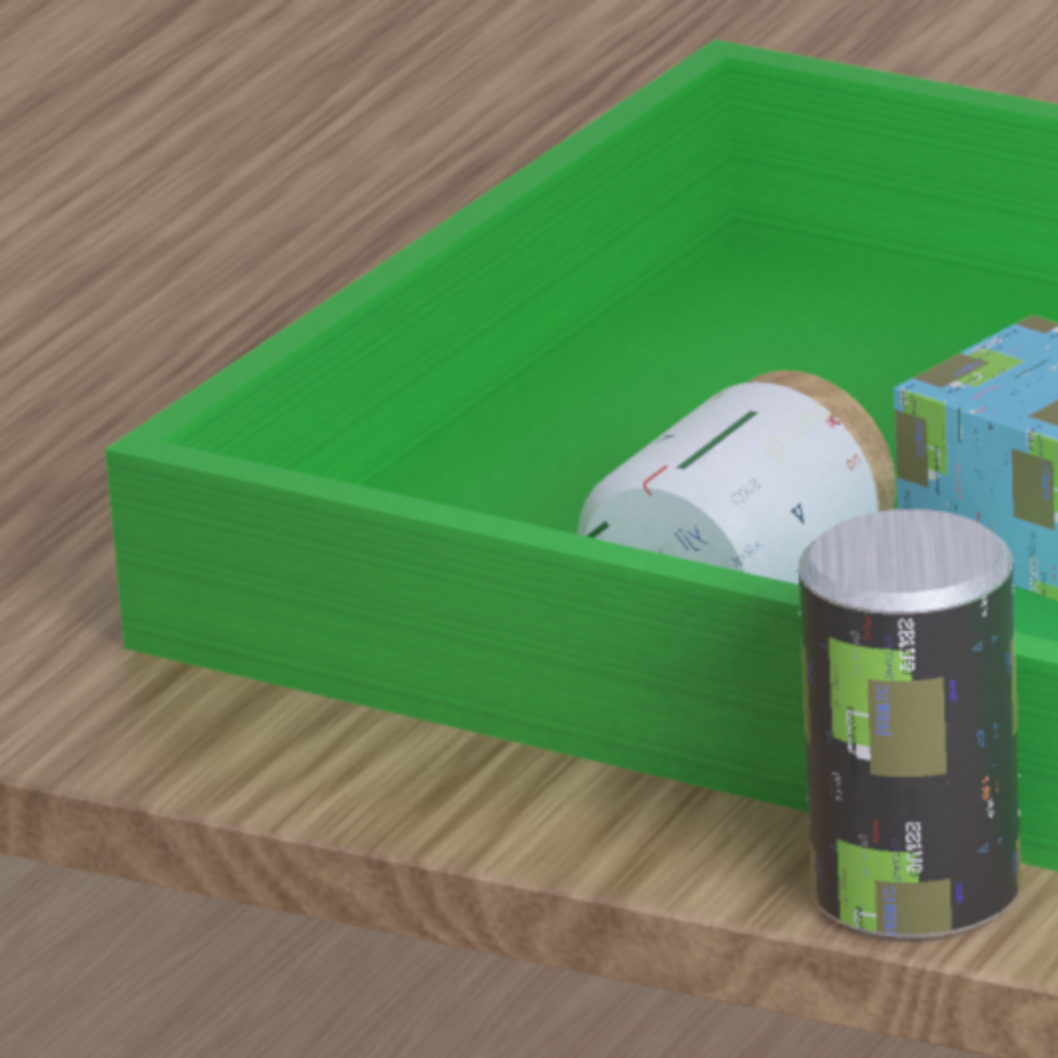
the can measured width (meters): 0.07
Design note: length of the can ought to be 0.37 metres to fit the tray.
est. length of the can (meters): 0.13
